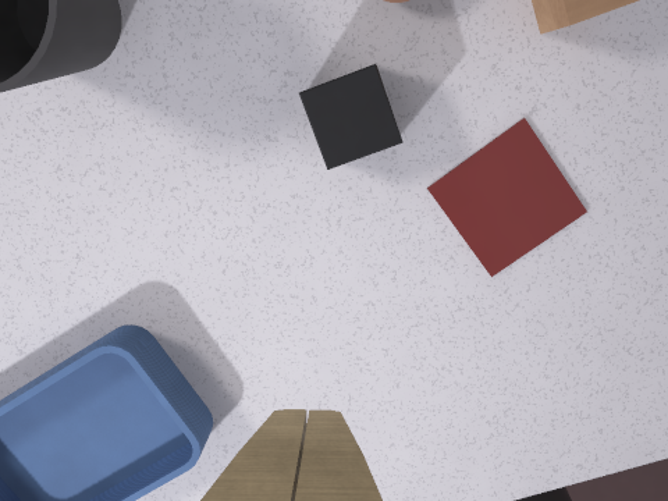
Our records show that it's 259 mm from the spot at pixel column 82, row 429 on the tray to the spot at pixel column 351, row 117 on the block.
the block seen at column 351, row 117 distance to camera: 301 mm
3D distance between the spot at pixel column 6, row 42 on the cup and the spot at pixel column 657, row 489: 1433 mm
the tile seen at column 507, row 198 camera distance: 344 mm
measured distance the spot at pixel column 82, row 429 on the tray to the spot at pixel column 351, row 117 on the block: 259 mm
